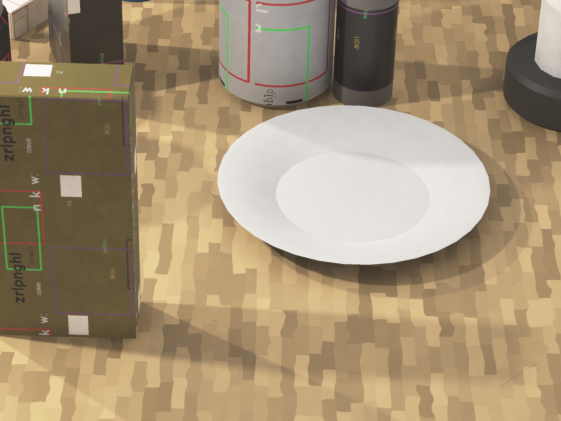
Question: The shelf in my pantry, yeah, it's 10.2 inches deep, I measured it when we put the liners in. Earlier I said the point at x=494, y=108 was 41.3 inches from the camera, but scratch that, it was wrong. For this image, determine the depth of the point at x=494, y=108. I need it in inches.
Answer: 55.3

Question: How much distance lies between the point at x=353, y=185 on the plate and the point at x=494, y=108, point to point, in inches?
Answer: 6.1

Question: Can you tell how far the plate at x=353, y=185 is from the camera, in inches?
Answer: 51.7

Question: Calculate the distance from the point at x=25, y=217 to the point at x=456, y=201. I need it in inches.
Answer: 12.7

